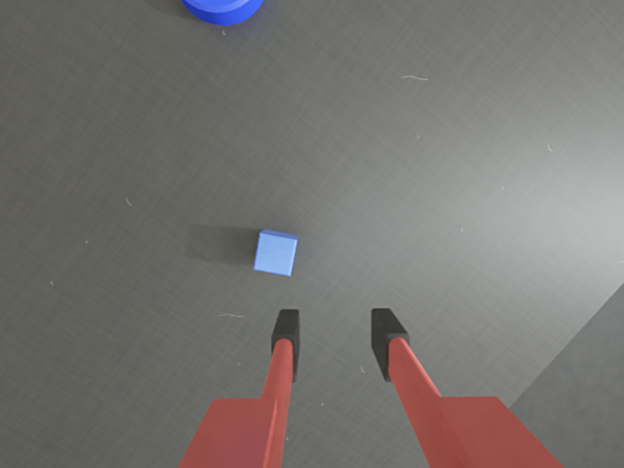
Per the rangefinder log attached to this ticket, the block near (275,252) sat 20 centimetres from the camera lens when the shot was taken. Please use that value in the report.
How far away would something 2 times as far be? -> 40 centimetres.
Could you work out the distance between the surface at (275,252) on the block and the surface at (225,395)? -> ~15.5 centimetres.
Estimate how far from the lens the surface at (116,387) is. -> ~24.1 centimetres.
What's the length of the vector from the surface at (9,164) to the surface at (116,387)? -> ~21.3 centimetres.
